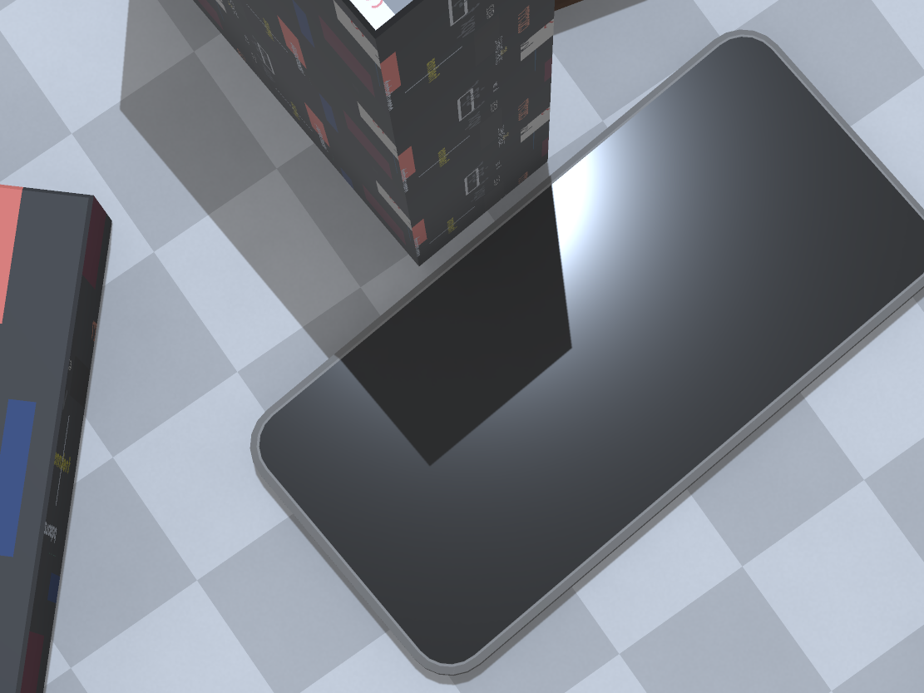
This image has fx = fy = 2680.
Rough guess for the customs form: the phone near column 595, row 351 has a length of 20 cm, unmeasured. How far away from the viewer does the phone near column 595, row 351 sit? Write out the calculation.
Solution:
Actual span ≈ 14.0 cm
Opposite edges: (338, 566), (853, 131)
Span in pixels = √((853 - 338)² + (566 - 131)²) = 674 px
Distance = focal length · actual span / span in pixels = 2680 · 14.0 / 674 = 55.7 cm
